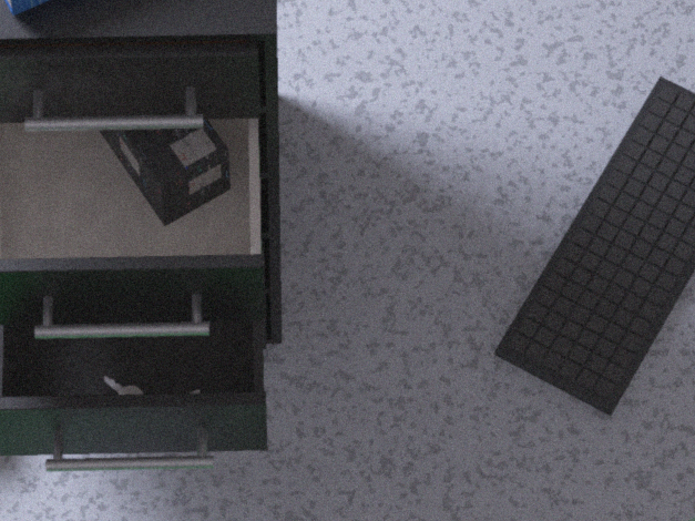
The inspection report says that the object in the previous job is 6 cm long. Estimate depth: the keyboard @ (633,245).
276 cm
